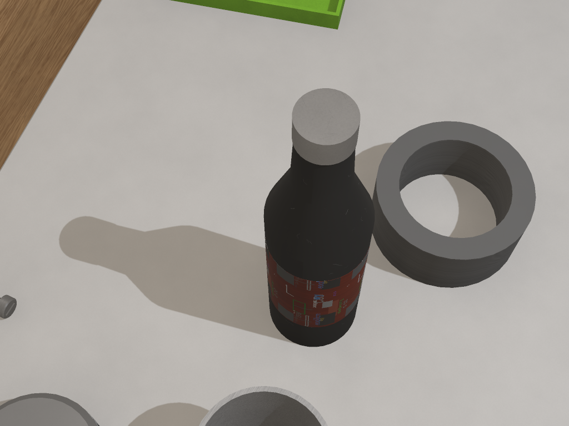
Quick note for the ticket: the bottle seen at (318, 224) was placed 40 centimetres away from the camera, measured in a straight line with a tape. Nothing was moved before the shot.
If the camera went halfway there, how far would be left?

Going by the figure you gave, it's 20 centimetres.

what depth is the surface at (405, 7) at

The depth is 67.5 centimetres.

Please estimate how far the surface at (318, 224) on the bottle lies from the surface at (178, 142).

It comes to 24.3 centimetres.

